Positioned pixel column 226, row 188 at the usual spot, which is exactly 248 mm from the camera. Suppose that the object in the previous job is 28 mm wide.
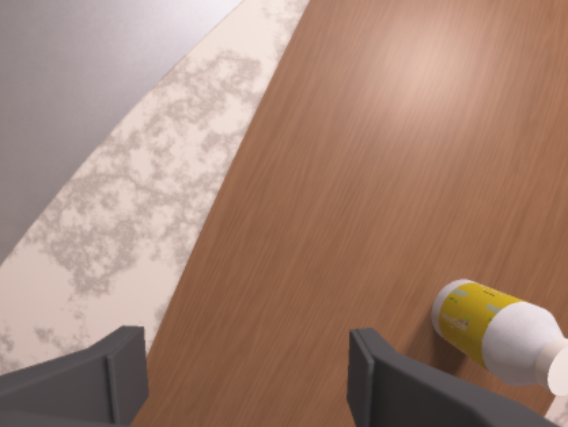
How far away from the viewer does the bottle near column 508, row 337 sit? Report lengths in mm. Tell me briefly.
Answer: The camera is 180 millimeters from the bottle near column 508, row 337.
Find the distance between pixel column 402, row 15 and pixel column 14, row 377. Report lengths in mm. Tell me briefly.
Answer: It comes to 265 millimeters.
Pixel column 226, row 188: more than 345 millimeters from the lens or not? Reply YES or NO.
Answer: NO.
